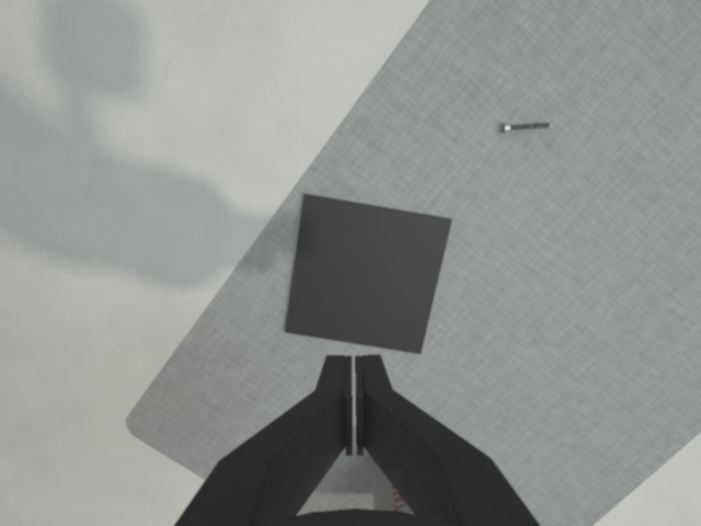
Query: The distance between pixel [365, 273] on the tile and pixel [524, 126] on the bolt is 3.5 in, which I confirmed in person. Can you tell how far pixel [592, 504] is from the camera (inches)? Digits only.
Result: 8.5
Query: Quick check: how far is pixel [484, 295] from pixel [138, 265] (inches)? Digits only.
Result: 6.2
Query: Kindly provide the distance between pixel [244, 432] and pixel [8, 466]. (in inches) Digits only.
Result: 5
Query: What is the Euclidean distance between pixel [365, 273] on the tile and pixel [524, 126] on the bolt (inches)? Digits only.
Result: 3.5
